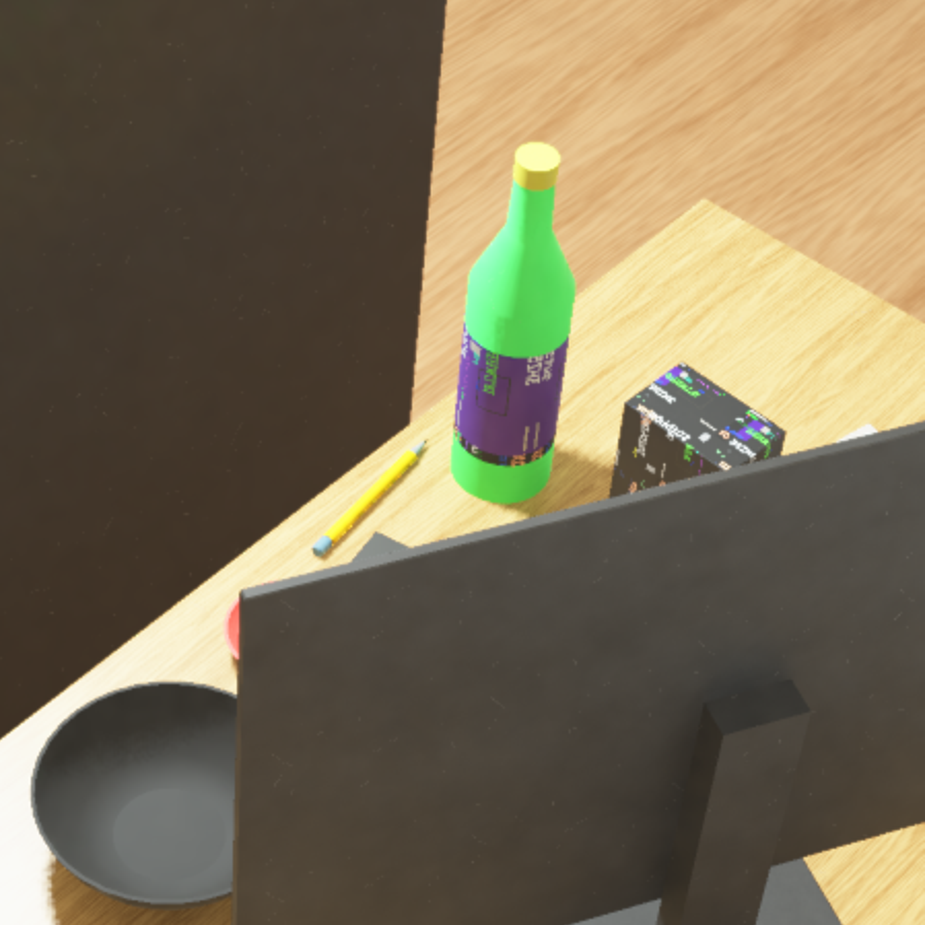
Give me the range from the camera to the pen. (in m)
Roughly 2.03 metres.
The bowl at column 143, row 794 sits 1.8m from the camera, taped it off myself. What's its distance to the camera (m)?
That's 1.8 metres.
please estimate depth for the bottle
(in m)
Depth: 1.88 metres.
